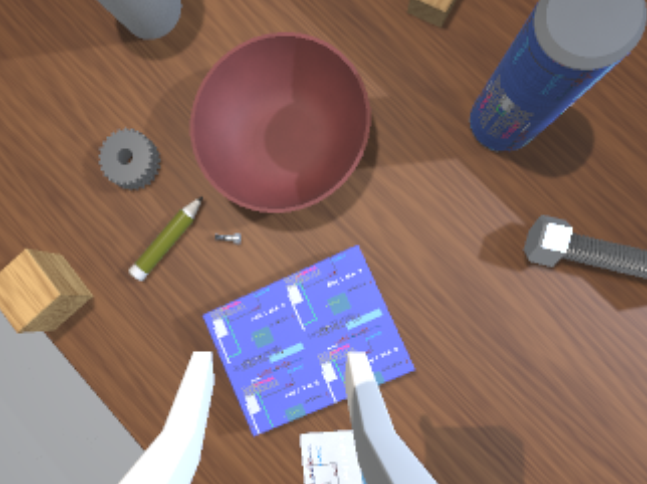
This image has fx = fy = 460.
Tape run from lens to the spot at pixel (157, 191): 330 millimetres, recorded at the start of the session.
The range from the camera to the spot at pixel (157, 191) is 330 millimetres.
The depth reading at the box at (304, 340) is 288 millimetres.
